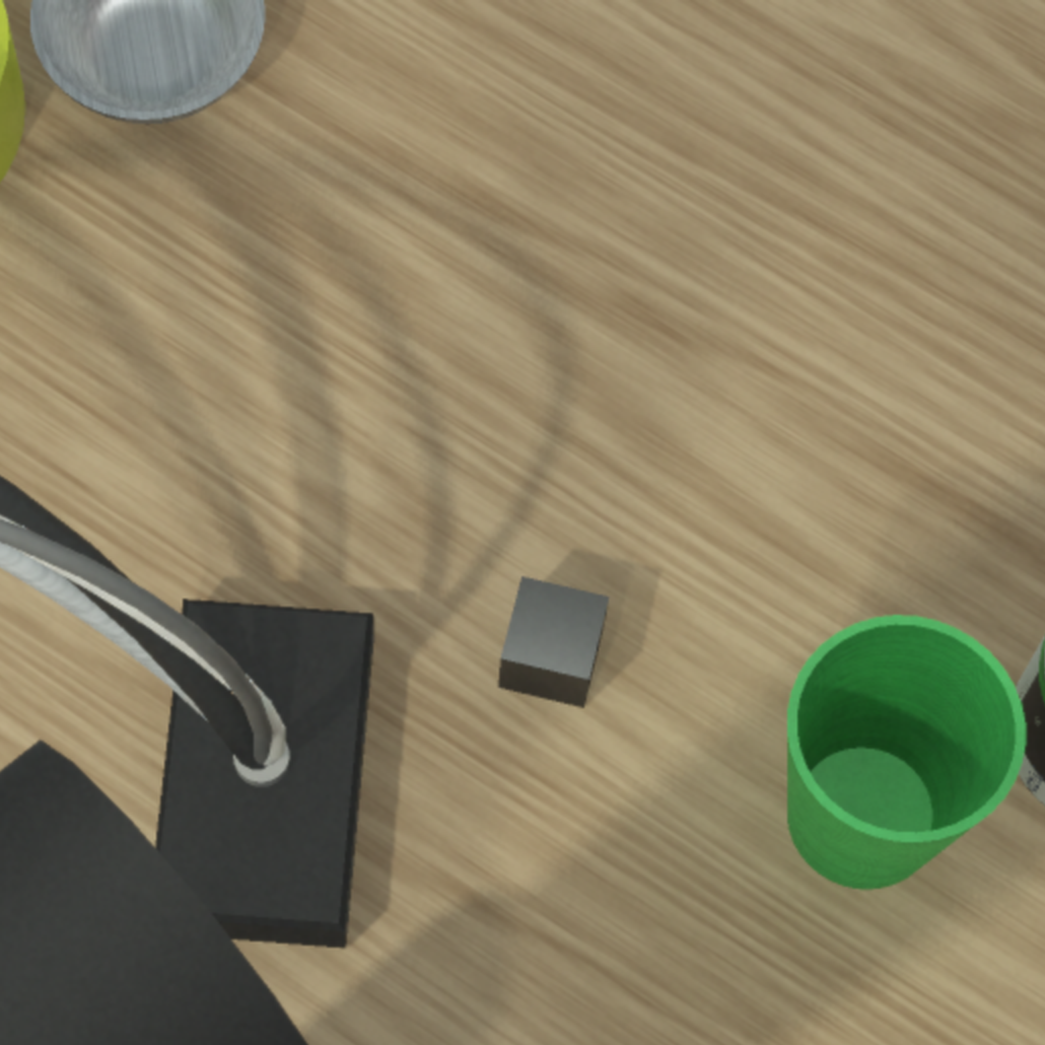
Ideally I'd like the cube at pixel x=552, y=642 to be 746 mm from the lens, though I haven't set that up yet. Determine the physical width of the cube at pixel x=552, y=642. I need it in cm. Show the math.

Depth ≈ 99.4 cm
Edges: (507, 630), (598, 653)
Span in the image = √((598 − 507)² + (653 − 630)²) = 94 px
Focal length ≈ 3090 px
Real span = depth × span in the image / focal length = 99.4 × 94 / 3090 = 3.0 cm
